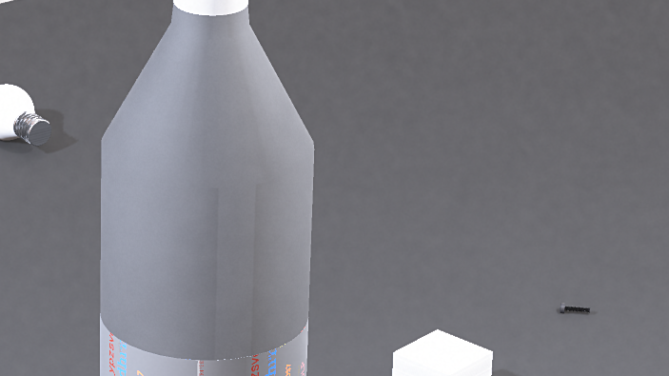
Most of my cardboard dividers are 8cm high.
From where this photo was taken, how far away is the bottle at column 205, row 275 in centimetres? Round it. Roughly 130cm.
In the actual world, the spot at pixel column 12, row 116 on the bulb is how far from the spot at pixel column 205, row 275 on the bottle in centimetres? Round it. Roughly 60cm.
